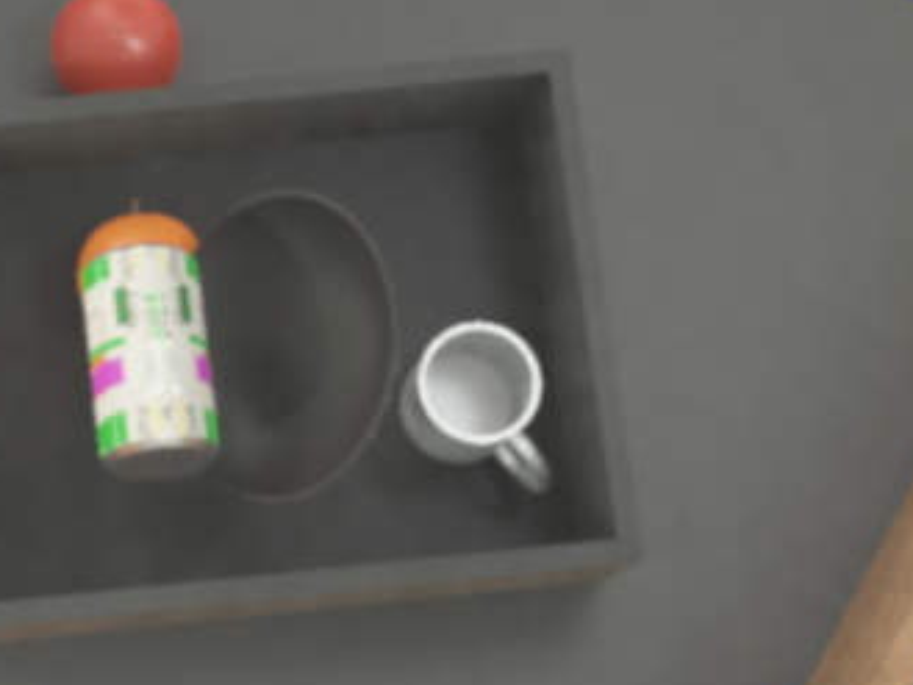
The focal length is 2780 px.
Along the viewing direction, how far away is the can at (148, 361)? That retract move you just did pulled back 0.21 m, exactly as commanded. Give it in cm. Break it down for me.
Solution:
True size: about 6.5 cm
Edge pixels: (91, 367), (207, 355)
Size in the image = sqrt((207 - 91)^2 + (367 - 355)^2) = 117 px
Depth = focal length * true size / size in the image = 2780 * 6.5 / 117 = 154.4 cm
